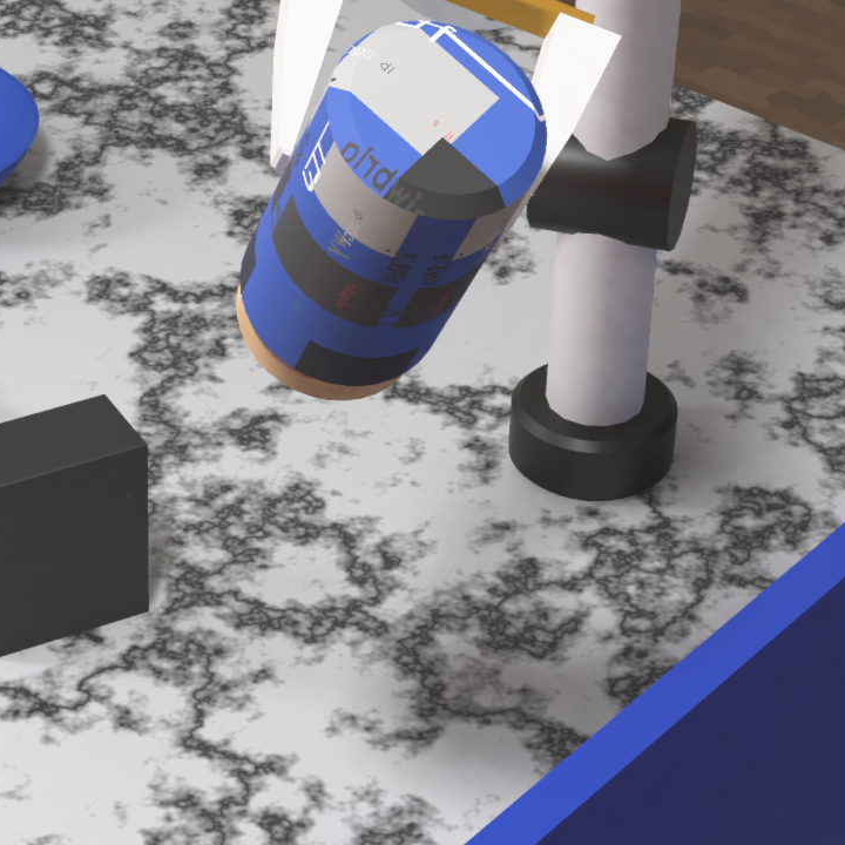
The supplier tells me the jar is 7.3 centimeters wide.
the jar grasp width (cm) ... 7.3
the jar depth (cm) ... 118.1
